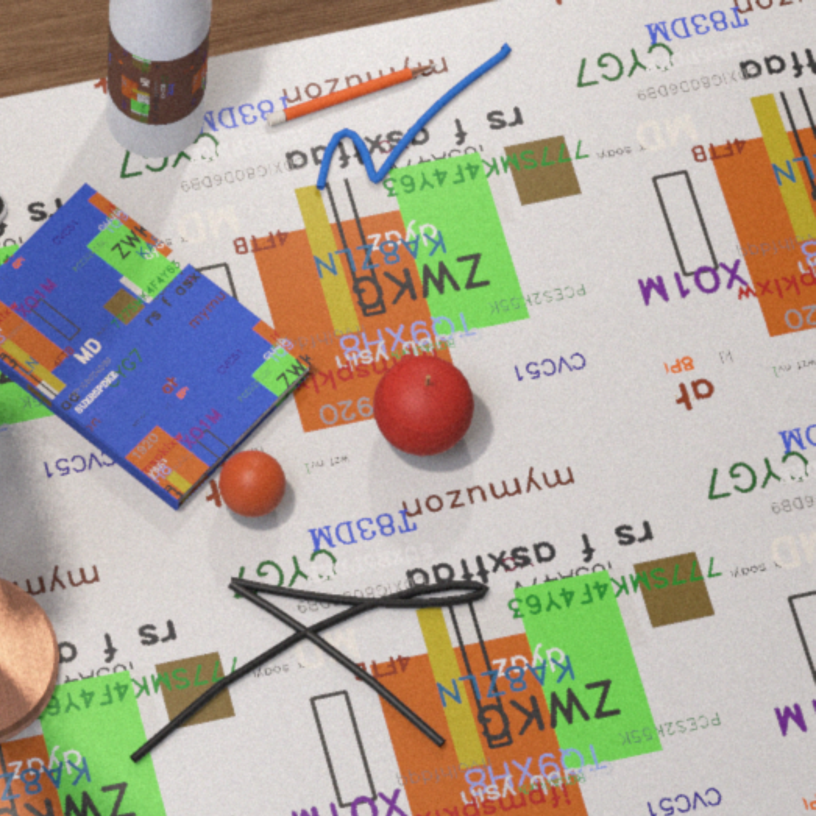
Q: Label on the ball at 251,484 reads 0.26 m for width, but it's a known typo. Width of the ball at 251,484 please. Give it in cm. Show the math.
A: Depth ~ 286.7 cm
Edge pixels: (219, 483), (284, 483)
Size in pixels = 284 - 219 = 65 px
Focal length ~ 4900 px
Actual size = depth * size in pixels / focal length = 286.7 * 65 / 4900 = 3.8 cm
